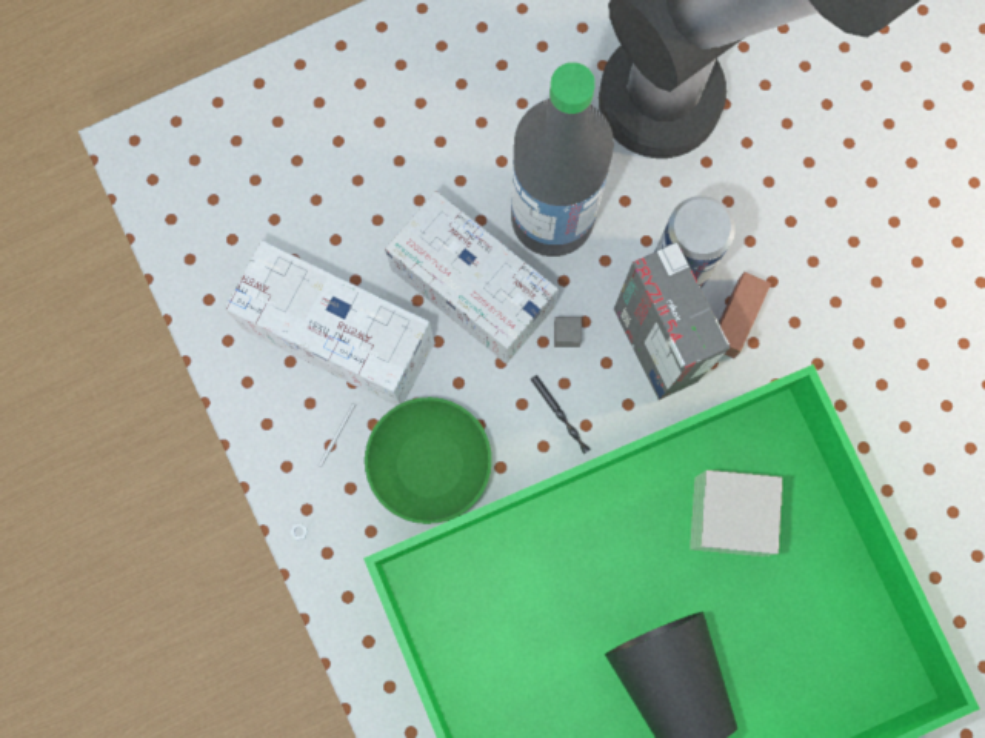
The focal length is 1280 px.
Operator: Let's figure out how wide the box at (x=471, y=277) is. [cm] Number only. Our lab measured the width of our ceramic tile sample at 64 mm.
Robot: 8.1
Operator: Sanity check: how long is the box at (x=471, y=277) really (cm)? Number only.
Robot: 13.9
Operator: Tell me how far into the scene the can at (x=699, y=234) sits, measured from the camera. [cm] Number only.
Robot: 101.2
